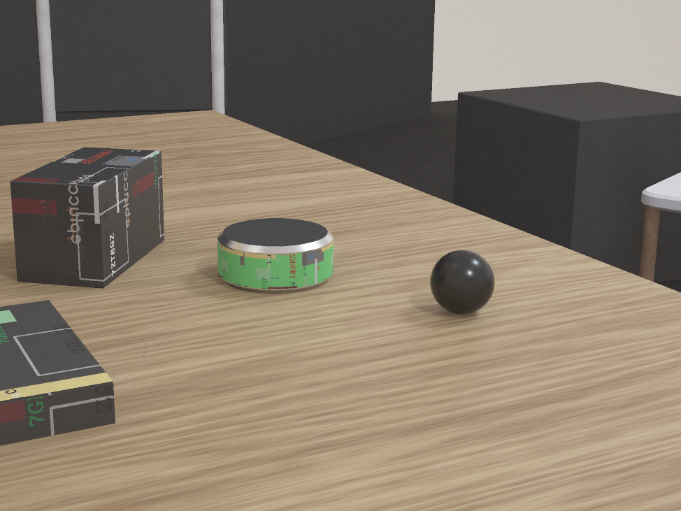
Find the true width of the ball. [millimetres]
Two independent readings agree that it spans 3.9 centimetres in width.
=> 39 mm
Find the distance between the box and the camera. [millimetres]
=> 717 mm
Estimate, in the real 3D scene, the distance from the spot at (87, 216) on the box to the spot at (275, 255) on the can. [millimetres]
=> 127 mm
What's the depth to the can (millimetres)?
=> 708 mm
